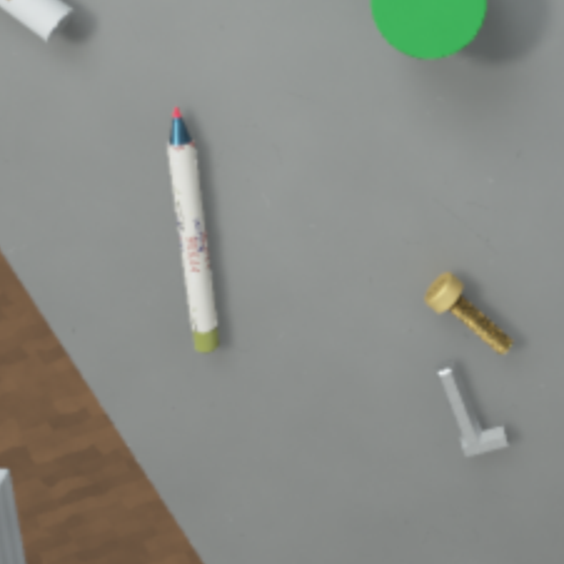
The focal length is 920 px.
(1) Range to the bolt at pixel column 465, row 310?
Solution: It's about 35.6 cm away.
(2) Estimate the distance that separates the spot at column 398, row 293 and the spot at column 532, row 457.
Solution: ~9.7 cm
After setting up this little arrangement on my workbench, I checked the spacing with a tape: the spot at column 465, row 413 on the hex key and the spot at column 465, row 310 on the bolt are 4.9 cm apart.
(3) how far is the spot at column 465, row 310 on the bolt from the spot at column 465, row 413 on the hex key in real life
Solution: It comes to 4.9 cm.
